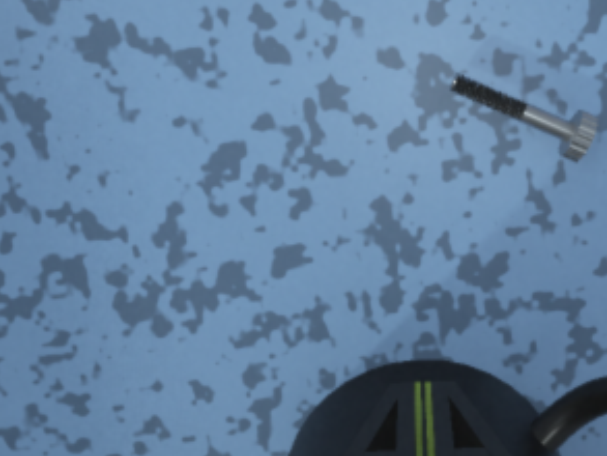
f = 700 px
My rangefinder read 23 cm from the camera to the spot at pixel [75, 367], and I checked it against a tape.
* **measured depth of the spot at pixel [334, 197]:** 20.7 cm
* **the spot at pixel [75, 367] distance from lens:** 23 cm
